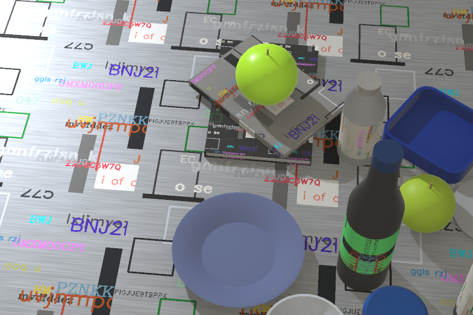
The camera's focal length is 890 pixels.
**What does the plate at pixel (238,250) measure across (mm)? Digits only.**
156

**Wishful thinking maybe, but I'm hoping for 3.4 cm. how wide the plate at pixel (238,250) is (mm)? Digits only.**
156

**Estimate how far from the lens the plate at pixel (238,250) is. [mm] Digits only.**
1060

